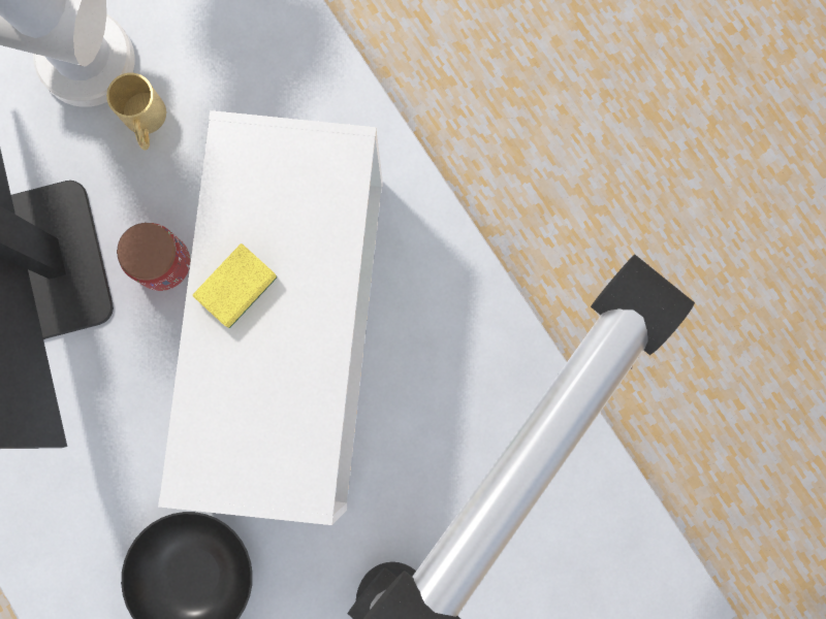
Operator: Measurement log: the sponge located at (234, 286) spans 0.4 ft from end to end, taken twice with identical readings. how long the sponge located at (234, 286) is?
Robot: 0.4 ft.
